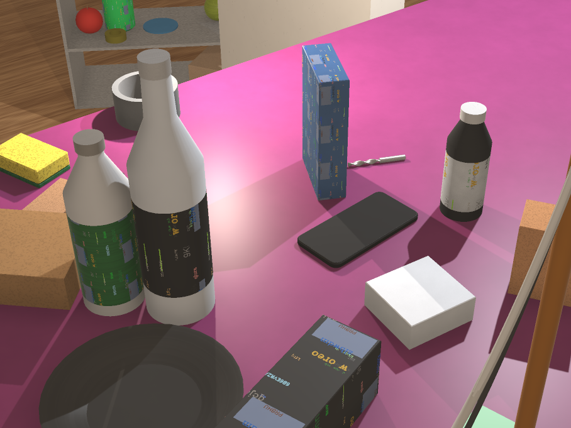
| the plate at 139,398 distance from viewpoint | 899 millimeters |
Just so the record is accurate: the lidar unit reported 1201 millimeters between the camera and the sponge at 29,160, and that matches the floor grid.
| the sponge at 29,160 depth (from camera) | 1201 millimeters |
